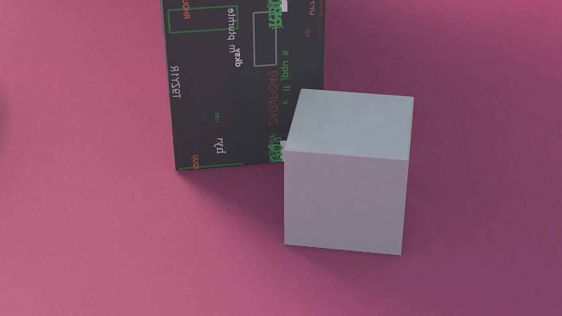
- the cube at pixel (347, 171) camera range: 28.4 centimeters.
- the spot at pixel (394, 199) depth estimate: 28.7 centimeters.
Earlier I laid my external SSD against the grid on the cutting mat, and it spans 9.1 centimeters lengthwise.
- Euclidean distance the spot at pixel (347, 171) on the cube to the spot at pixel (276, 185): 5.1 centimeters.
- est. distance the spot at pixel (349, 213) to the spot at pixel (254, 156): 5.7 centimeters.
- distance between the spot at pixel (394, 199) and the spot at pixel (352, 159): 1.8 centimeters.
